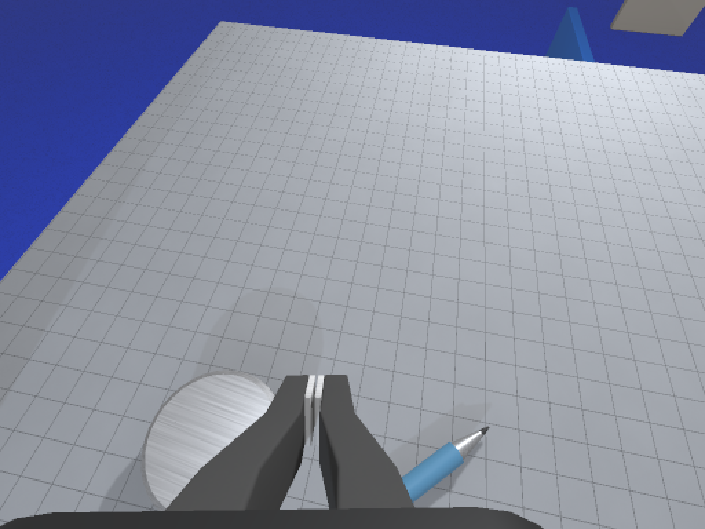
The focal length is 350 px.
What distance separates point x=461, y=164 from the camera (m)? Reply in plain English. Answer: Close to 0.39 m.
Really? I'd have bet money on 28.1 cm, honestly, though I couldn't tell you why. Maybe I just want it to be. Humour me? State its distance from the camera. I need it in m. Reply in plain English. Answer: That's 0.39 m.
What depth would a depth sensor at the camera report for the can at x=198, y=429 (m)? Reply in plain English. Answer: It's roughly 0.212 m from the lens.
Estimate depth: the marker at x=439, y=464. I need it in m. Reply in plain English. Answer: It's about 0.221 m away.
